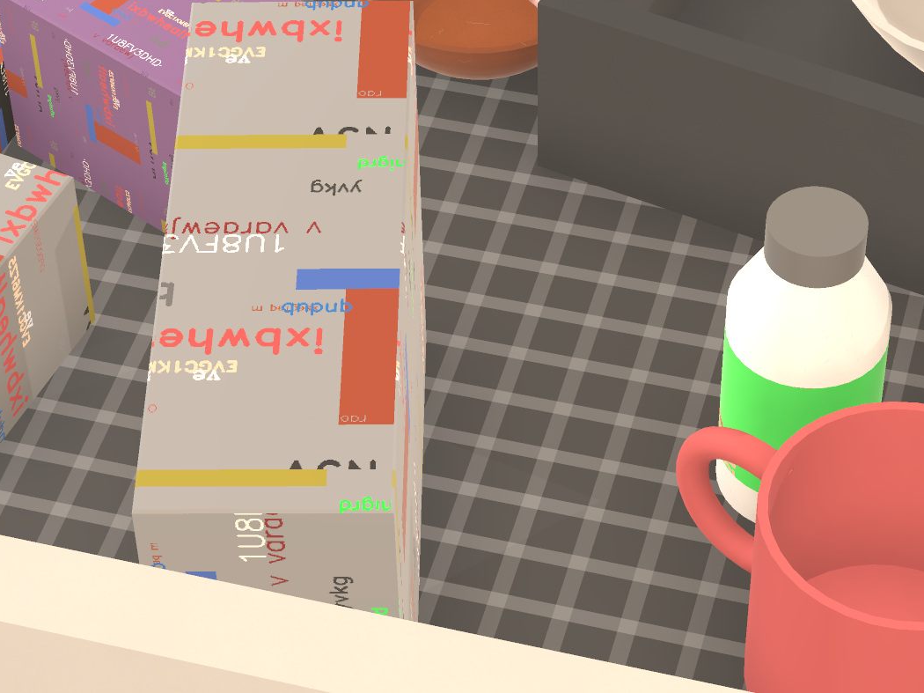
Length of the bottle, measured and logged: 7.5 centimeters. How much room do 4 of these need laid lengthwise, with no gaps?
30 centimeters
